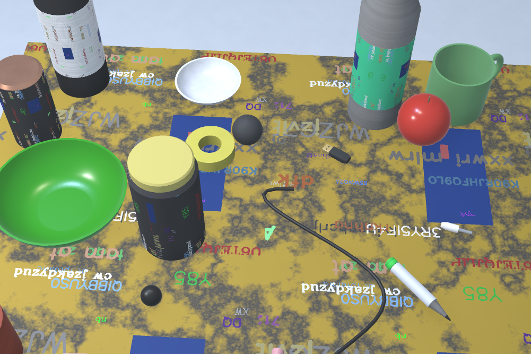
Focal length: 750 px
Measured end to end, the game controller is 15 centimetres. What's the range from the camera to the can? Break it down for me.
True size: about 11.9 cm
Opposite edges: (11, 56), (39, 142)
Size in pixels = sqrt((39 - 11)^2 + (142 - 56)^2) = 90 px
Distance from the camera = focal length * true size / size in pixels = 750 * 11.9 / 90 = 99.2 cm
